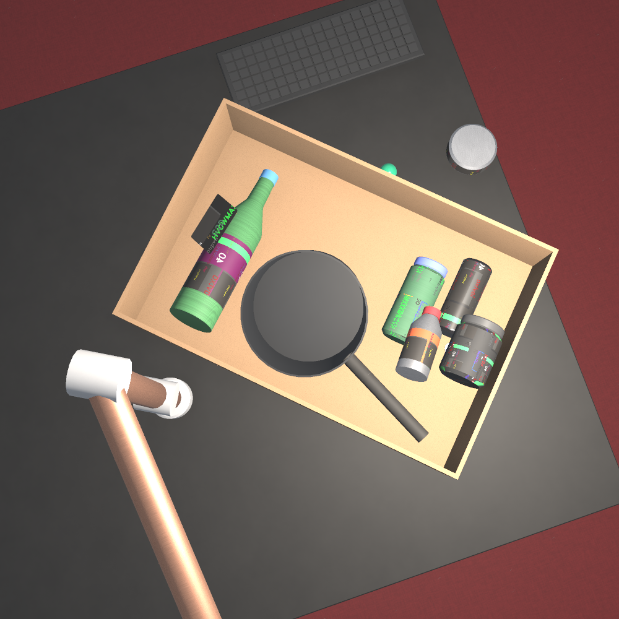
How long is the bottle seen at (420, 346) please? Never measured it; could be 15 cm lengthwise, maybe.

12 cm

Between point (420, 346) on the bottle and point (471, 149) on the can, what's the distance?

38 cm

